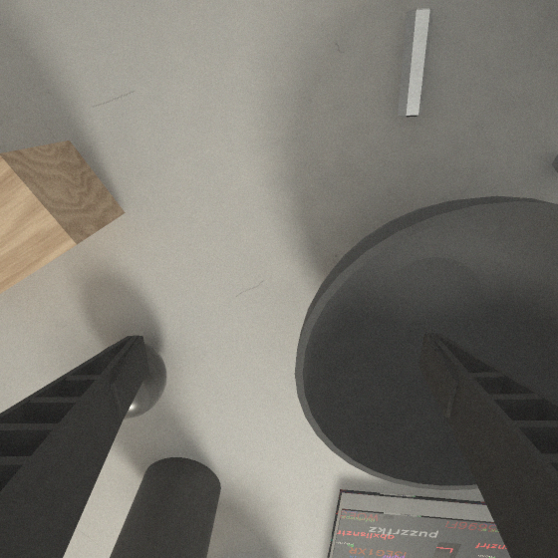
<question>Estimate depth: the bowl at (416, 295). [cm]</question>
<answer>18.1 cm.</answer>
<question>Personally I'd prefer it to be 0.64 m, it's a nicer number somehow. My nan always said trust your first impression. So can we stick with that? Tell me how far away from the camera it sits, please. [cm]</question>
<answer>18.1 cm.</answer>
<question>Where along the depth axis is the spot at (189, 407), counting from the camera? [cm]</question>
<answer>22.9 cm.</answer>
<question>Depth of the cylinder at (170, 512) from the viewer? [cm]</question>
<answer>21.7 cm.</answer>
